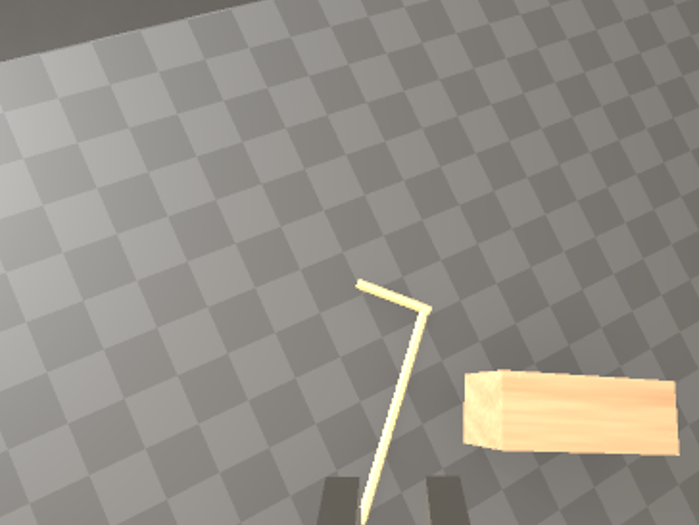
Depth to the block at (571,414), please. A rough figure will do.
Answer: 16 centimetres
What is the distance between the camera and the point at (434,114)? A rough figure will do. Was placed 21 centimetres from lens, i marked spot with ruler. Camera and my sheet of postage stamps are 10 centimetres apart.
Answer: 21 centimetres
